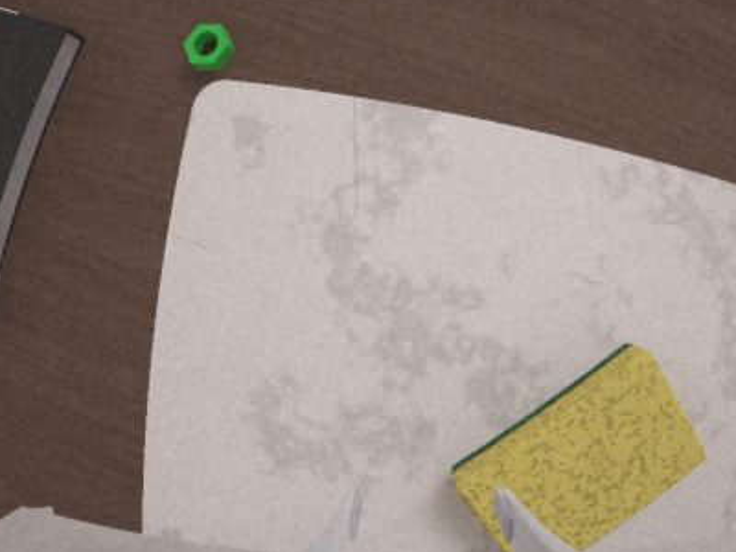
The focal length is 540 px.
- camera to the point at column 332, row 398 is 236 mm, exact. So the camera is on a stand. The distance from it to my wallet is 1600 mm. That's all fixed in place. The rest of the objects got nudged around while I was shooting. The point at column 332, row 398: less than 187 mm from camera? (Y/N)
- N
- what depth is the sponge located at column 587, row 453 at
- 205 mm
